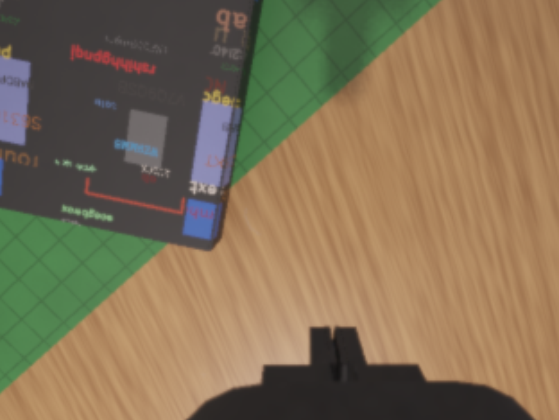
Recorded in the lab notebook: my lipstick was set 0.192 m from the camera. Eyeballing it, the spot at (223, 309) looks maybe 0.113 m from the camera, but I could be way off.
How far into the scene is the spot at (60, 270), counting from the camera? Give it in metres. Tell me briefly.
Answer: Depth: 0.217 m.
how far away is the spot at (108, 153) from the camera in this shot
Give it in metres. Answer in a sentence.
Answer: That's 0.183 m.
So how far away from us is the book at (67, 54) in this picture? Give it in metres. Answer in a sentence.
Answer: The book at (67, 54) sits about 0.179 m away.
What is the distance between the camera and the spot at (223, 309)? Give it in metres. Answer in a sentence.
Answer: That's 0.216 m.
